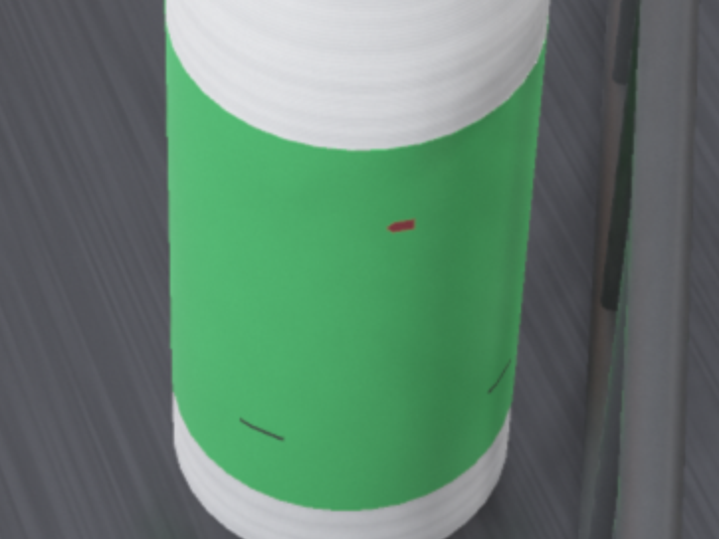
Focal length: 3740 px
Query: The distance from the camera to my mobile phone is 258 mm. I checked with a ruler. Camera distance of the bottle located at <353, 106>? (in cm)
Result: 52.1 cm
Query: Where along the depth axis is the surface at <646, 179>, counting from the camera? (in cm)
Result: 49.7 cm
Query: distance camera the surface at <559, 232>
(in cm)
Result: 65.2 cm
